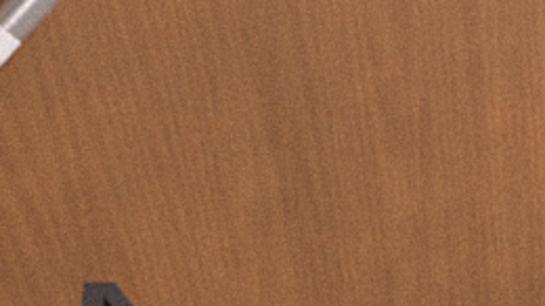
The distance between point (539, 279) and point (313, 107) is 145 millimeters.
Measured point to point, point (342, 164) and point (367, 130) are 16 millimeters apart.
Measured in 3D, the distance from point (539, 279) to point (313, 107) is 145 millimeters.
